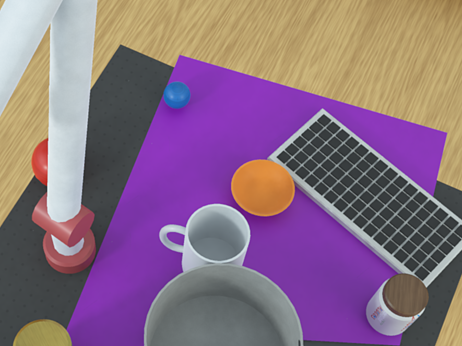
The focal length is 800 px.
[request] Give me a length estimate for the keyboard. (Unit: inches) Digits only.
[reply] 11.8
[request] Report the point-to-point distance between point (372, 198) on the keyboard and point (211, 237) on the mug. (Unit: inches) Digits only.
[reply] 9.9
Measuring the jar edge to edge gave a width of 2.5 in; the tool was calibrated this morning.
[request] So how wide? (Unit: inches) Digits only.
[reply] 2.5
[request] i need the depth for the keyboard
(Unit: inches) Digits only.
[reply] 47.9
